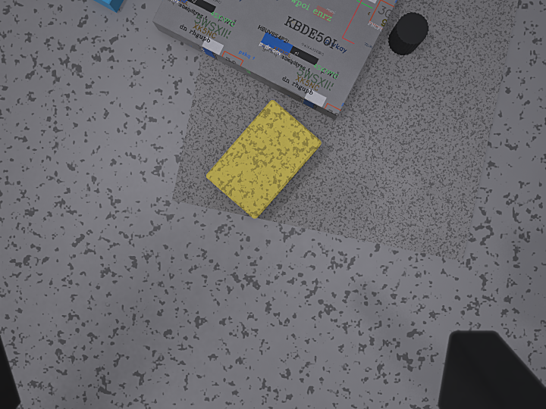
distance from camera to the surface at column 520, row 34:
37 centimeters.
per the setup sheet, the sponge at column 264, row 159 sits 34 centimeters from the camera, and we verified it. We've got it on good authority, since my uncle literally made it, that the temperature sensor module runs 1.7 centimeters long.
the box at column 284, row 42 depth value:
35 centimeters.
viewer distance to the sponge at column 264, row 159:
34 centimeters.
